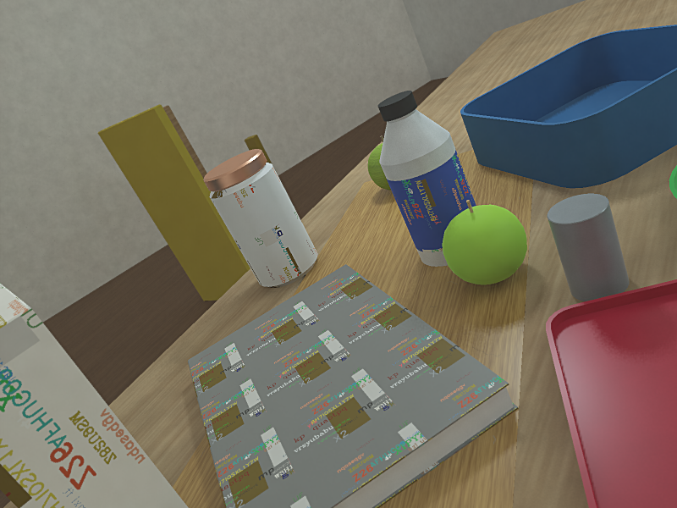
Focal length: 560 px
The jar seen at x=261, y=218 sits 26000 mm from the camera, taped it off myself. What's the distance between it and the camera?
26000 mm can't be right. It looks like about 566 mm.
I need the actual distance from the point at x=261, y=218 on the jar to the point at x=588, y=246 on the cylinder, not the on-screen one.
About 319 mm.
